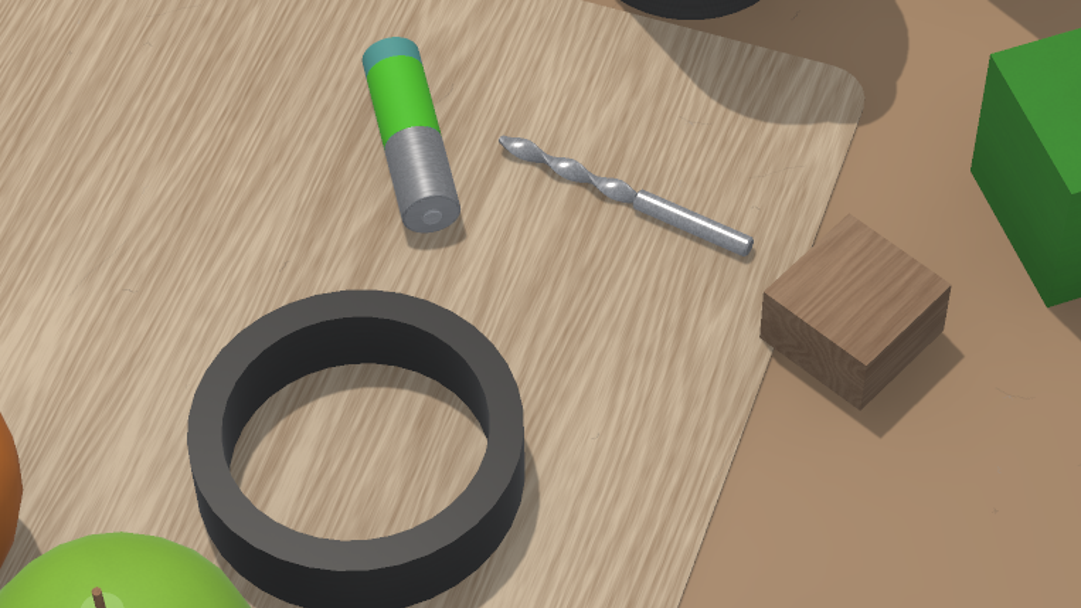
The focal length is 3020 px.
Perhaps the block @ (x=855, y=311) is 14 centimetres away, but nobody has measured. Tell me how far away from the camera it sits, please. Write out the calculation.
Physical size ~ 4.5 cm
Endpoints: (792, 265), (915, 355)
Size in pixels = sqrt((915 - 792)**2 + (355 - 265)**2) = 152 px
Depth = focal length * physical size / size in pixels = 3020 * 4.5 / 152 = 89.4 cm
